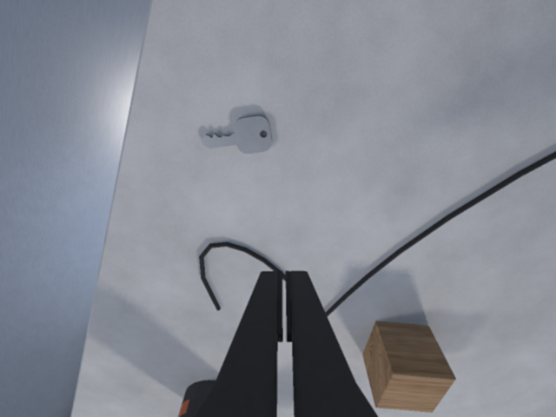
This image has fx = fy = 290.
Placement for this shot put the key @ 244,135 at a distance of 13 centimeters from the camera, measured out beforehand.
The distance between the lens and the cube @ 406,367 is 16.3 centimeters.
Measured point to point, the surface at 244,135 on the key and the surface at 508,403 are 30 centimeters apart.
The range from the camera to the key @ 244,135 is 13 centimeters.
